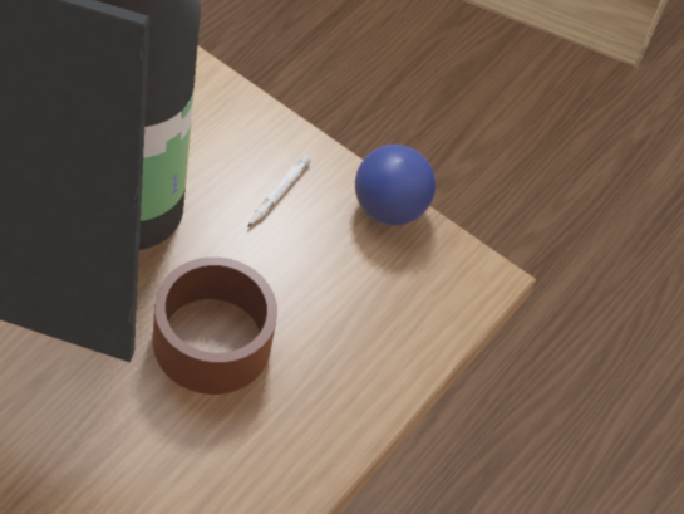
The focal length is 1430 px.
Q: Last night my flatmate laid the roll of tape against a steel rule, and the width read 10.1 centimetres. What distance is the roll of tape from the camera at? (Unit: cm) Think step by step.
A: Physical span = 10.1 cm (from the question)
Edges: (153, 325), (275, 325)
Span in pixels = 275 - 153 = 122 px
Distance from the camera = focal length * physical span / span in pixels = 1430 * 10.1 / 122 = 118.4 cm
